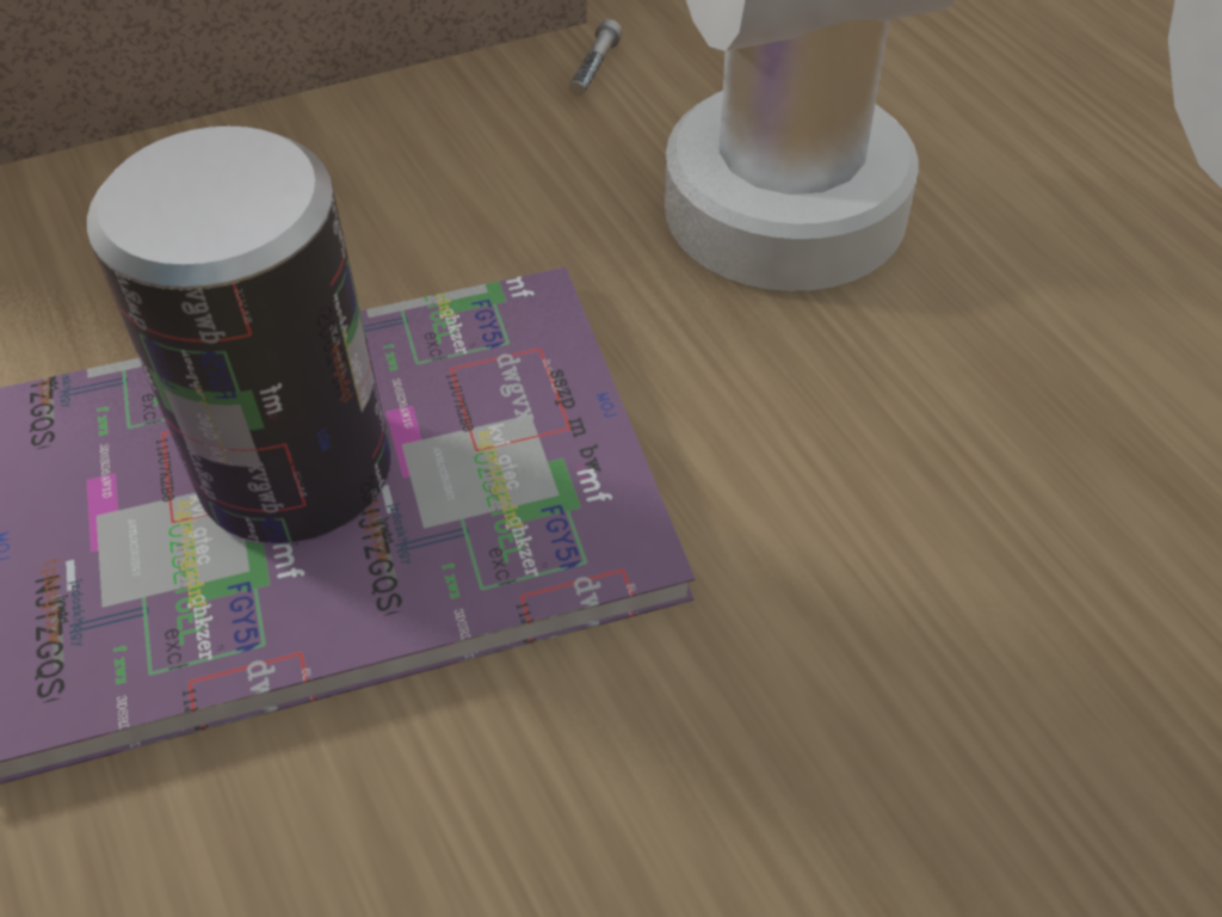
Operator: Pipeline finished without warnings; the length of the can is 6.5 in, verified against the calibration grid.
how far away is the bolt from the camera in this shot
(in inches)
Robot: 30.1 in
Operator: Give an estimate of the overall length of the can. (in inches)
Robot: 6.5 in
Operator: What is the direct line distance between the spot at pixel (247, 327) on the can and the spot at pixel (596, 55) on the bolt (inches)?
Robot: 15.6 in
